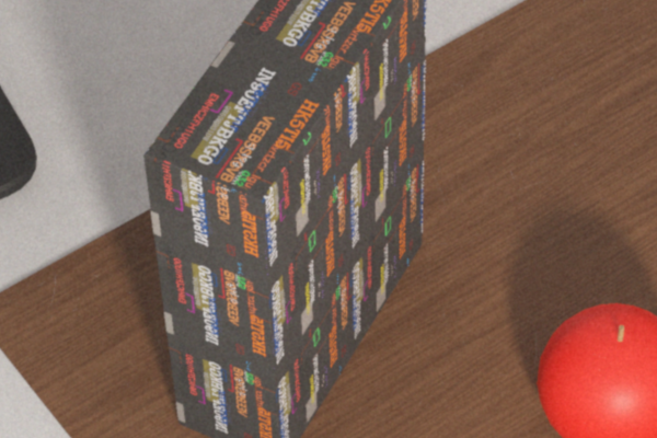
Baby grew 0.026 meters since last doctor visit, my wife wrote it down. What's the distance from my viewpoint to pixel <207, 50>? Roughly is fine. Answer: 1.33 meters
